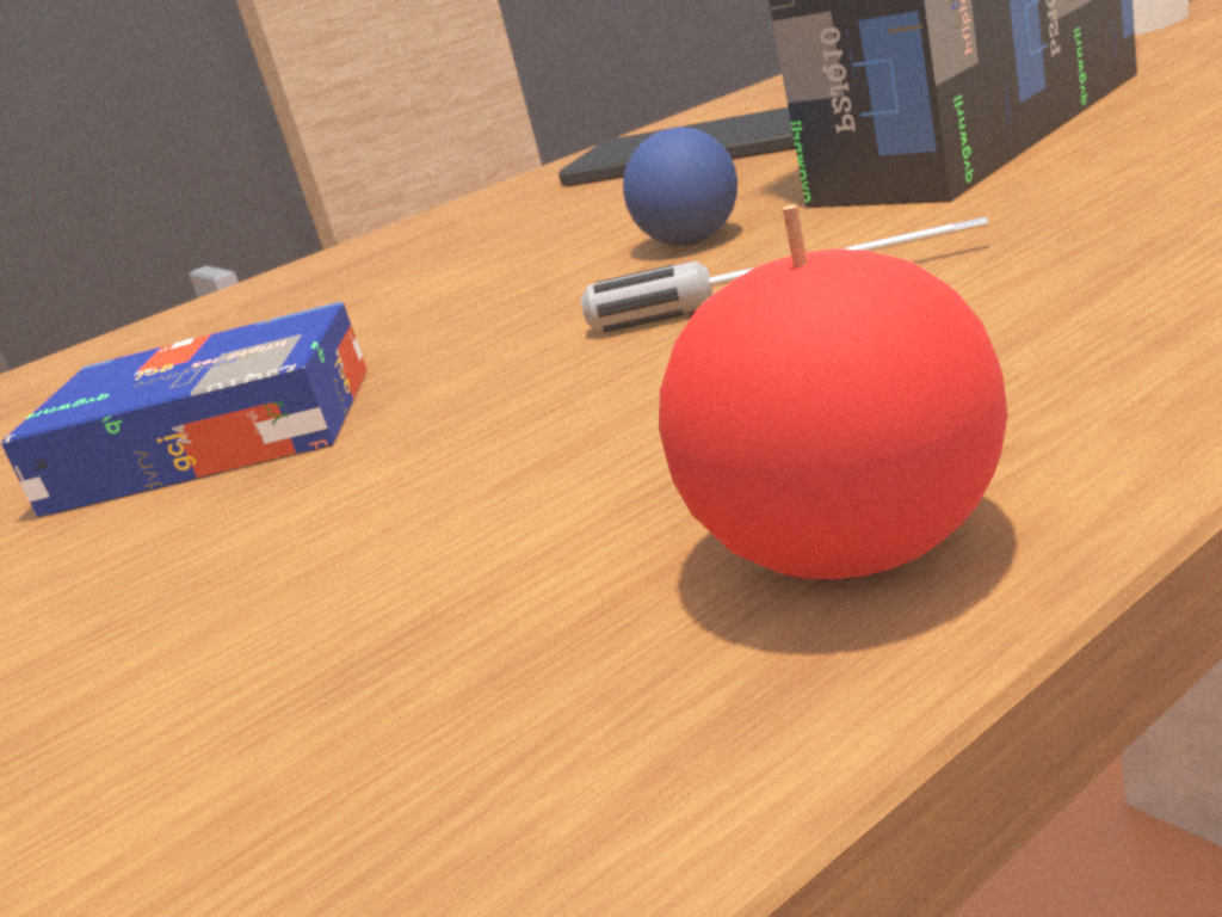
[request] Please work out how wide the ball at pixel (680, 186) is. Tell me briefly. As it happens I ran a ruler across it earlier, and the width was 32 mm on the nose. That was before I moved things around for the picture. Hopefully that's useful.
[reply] The ball at pixel (680, 186) measures 32 mm across.
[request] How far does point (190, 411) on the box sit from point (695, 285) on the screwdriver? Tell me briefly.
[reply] From point (695, 285) on the screwdriver to point (190, 411) on the box it is 119 mm.
